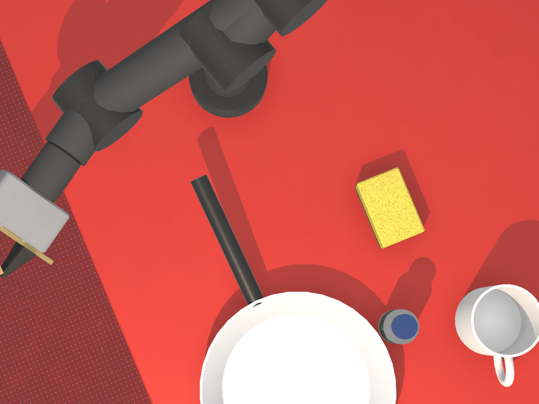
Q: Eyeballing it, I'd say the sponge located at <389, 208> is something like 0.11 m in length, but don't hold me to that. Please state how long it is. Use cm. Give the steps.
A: Distance ≈ 142.1 cm
Opposite edges: (376, 175), (402, 239)
Size in the image = √((402 − 376)² + (239 − 175)²) = 69 px
Focal length ≈ 1130 px
Real size = distance × size in the image ÷ focal length = 142.1 × 69 ÷ 1130 = 8.7 cm
